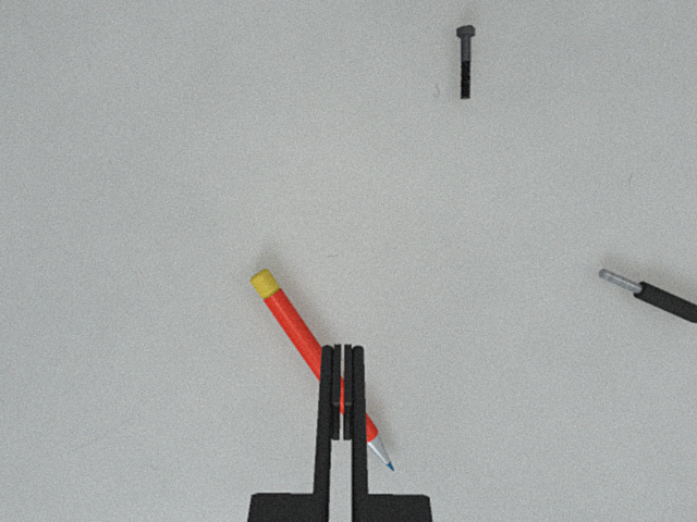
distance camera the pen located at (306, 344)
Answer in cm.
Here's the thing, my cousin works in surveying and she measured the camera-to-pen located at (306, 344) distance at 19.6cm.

19.6

